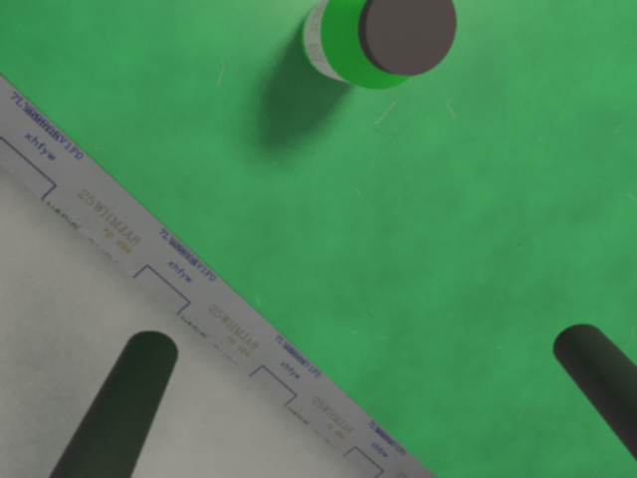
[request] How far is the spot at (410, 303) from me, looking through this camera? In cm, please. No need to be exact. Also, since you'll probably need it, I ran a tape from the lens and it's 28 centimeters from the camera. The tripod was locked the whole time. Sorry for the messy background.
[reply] 28 centimeters
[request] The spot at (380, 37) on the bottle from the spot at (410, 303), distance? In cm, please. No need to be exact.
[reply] about 18 centimeters
